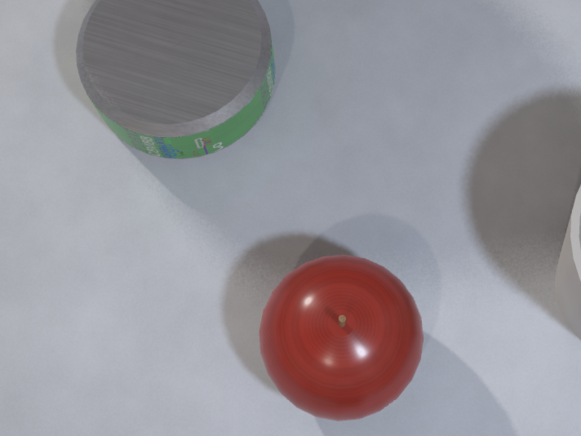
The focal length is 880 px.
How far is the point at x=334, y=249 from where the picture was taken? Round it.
The point at x=334, y=249 sits about 38 cm away.
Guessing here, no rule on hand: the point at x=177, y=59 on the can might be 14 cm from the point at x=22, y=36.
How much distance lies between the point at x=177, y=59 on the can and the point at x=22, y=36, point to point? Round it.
About 9 cm, straight-line.
